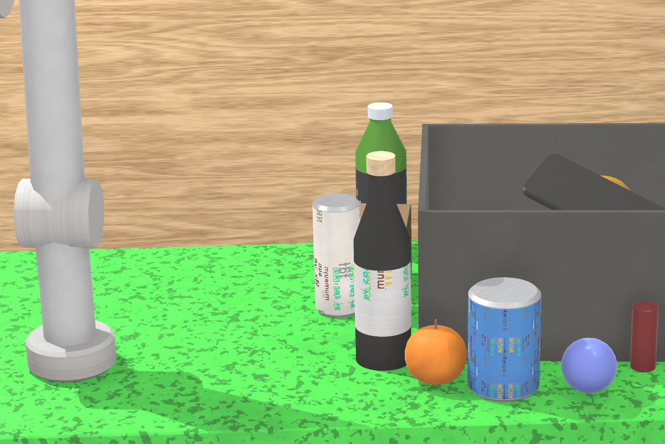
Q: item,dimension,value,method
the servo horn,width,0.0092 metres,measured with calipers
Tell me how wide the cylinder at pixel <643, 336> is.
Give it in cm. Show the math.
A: Depth ≈ 183.2 cm
Edge pixels: (631, 336), (656, 337)
Apparent size = √((656 - 631)² + (337 - 336)²) = 25 px
Focal length ≈ 1750 px
Physical size = depth × apparent size / focal length = 183.2 × 25 / 1750 = 2.6 cm
